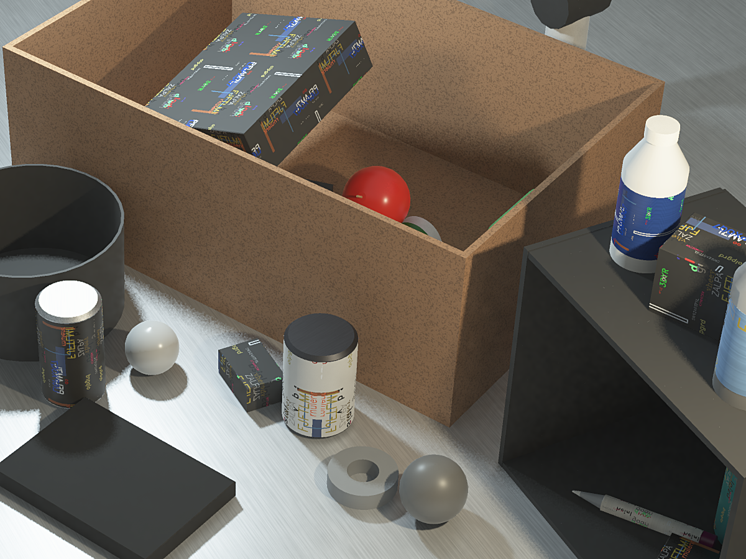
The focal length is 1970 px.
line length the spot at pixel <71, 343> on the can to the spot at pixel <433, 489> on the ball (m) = 0.39
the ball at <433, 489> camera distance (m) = 1.87
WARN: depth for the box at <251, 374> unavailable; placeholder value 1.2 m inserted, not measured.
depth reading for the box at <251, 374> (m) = 2.02
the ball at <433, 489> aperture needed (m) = 0.07
